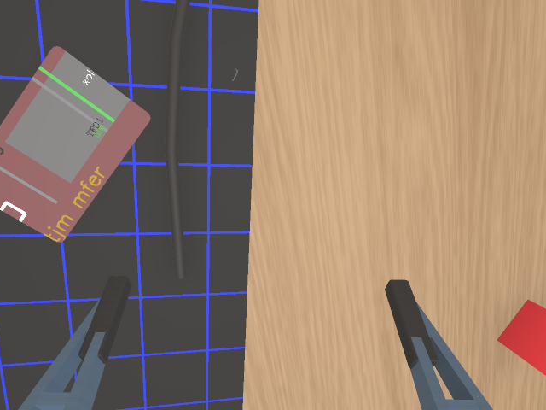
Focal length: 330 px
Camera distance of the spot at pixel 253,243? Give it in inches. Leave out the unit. 7.8
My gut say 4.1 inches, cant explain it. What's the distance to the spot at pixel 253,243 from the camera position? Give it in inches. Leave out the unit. 7.8
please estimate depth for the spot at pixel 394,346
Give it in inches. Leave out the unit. 9.5
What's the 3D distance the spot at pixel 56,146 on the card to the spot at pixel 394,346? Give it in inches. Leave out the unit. 9.9
